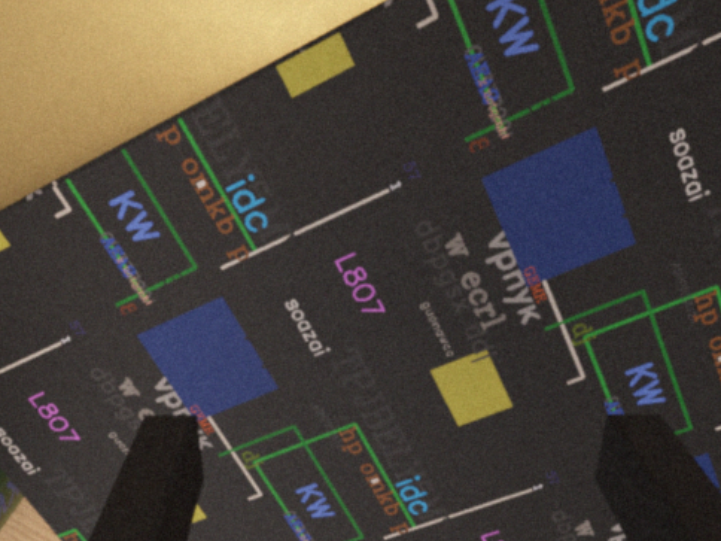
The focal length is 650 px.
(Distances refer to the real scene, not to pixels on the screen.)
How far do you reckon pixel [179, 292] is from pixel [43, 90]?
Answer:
2.7 inches
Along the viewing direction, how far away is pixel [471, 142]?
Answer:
5.4 inches
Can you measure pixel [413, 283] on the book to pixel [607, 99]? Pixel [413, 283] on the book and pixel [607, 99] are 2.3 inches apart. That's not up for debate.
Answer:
2.3 inches
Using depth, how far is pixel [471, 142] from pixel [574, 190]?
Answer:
1 inch
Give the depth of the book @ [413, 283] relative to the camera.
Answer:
6.3 inches
